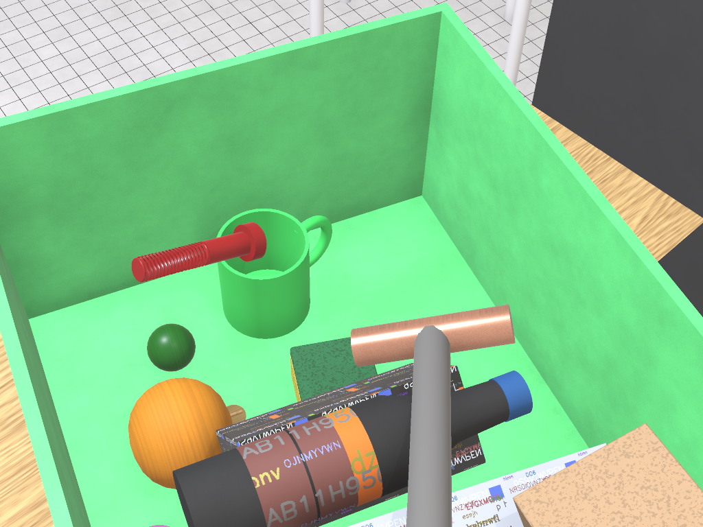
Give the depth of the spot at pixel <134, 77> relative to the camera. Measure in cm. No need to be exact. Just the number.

218

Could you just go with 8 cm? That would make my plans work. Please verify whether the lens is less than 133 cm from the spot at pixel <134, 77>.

No

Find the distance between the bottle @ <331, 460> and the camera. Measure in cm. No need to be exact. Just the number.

61

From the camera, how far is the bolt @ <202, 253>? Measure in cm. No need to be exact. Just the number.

80

